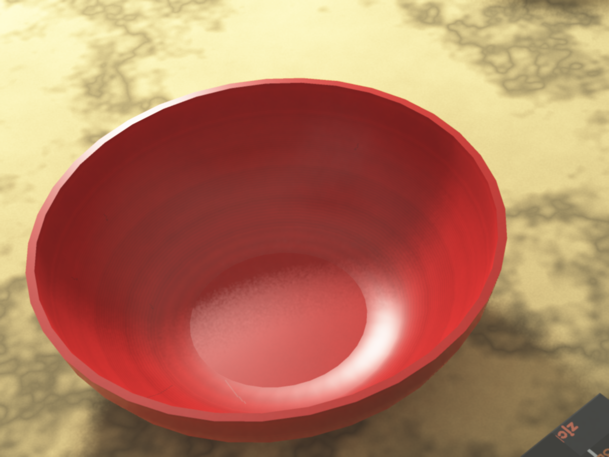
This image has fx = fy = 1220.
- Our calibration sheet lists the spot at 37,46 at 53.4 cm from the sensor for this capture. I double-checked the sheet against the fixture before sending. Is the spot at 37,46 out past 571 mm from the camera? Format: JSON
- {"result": false}
